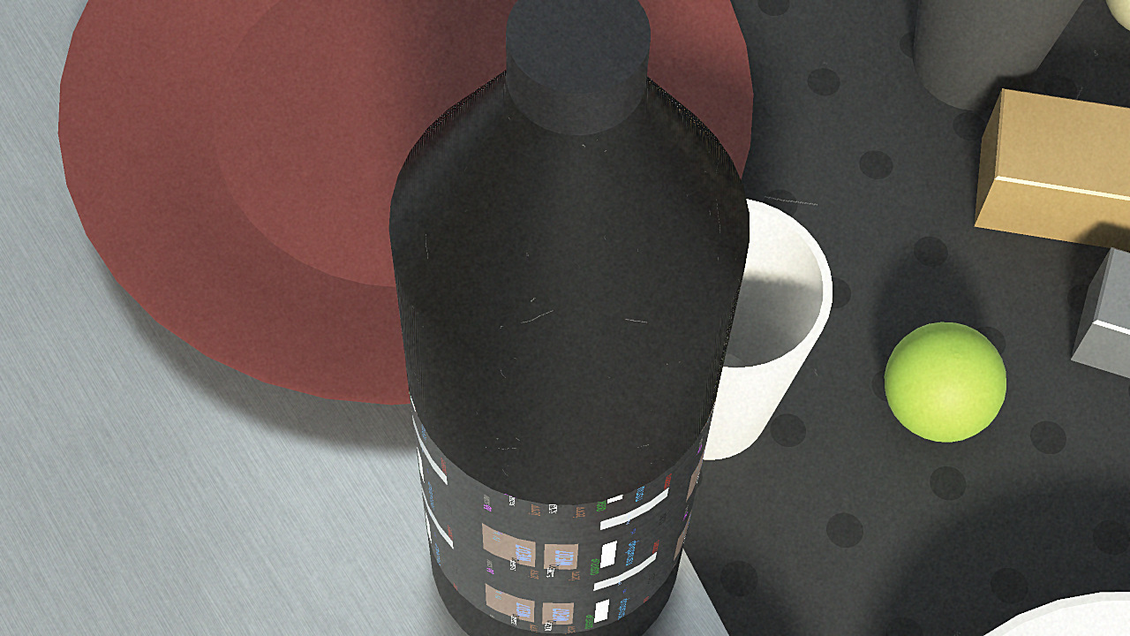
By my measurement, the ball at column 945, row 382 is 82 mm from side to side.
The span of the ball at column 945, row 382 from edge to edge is 82 mm.
